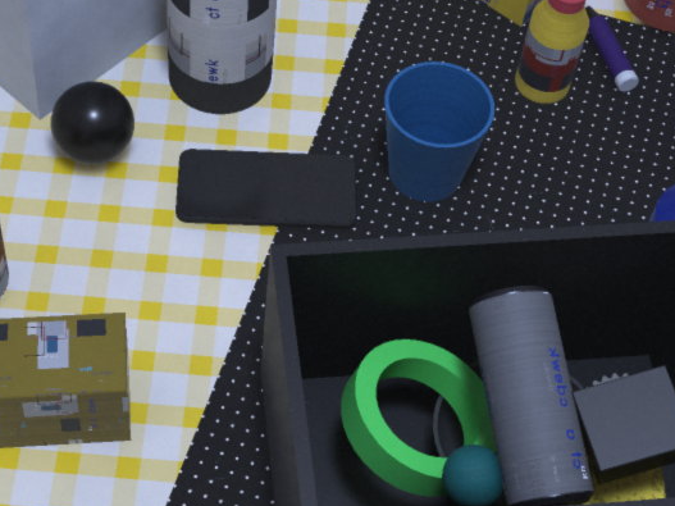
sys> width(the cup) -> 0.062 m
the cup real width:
0.062 m
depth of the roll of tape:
0.716 m
